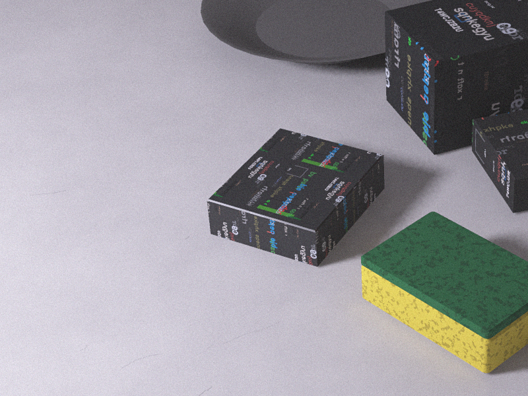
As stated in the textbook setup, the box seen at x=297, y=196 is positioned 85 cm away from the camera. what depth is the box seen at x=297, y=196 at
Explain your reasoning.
Depth = 85.0 cm (your figure)
No estimate is needed, so the answer is 85.0 cm.
